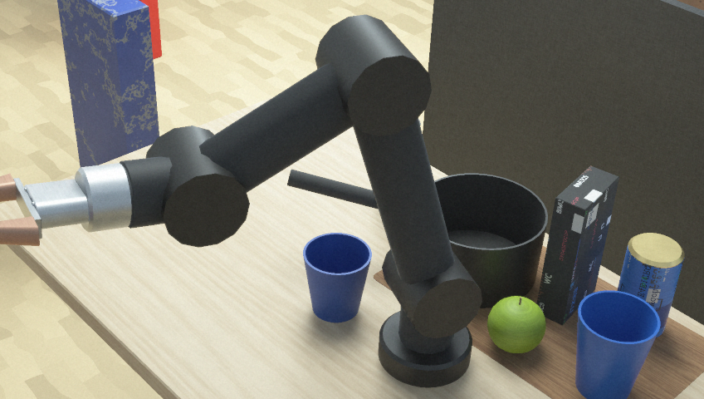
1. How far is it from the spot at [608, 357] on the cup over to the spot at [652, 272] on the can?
139 mm.
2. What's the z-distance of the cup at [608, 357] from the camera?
1128 mm.
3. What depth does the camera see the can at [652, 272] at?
1208 mm.
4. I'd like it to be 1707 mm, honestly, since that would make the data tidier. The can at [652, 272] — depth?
1208 mm.
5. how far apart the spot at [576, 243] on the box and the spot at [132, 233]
600 mm.
